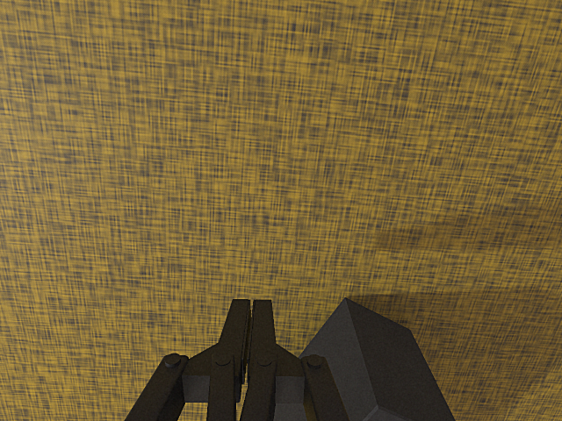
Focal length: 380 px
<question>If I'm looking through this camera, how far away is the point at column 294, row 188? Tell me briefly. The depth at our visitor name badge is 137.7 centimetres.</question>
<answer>It's about 18 centimetres away.</answer>
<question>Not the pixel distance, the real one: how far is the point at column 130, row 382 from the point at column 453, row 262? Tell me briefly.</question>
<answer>That's roughly 19.5 centimetres.</answer>
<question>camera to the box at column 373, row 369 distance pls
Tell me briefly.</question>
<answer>The box at column 373, row 369 sits about 16 centimetres away.</answer>
